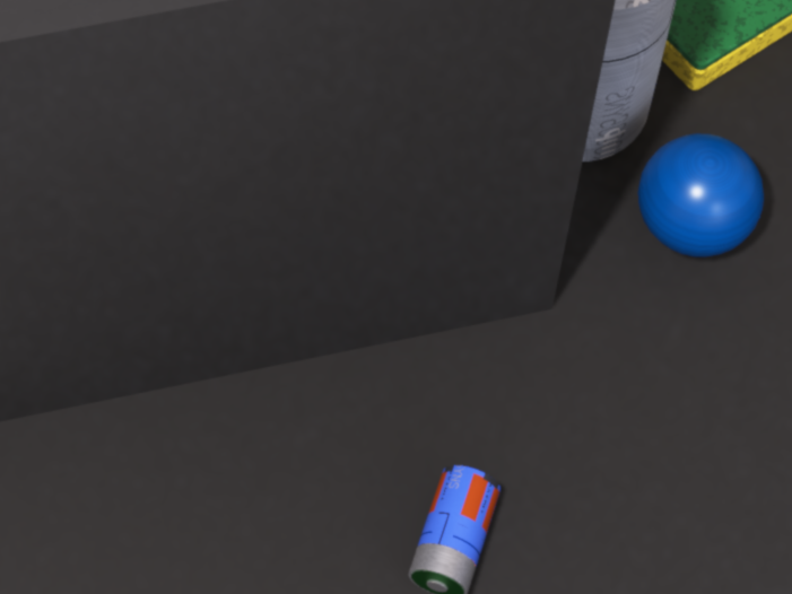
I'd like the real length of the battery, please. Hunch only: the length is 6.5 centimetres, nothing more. about 5.5 centimetres
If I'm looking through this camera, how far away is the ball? about 95.3 centimetres
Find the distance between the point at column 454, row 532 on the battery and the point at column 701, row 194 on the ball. about 19 centimetres
